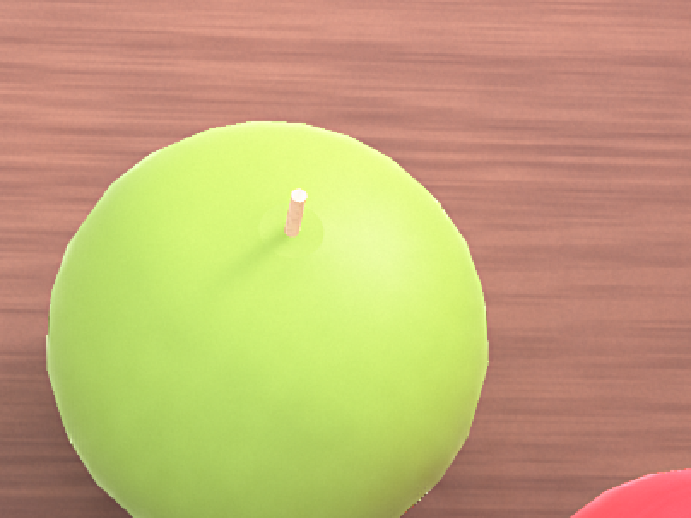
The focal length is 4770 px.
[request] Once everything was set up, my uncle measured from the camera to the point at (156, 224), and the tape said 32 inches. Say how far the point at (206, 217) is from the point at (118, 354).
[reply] 1.1 inches
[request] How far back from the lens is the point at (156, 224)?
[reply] 32 inches
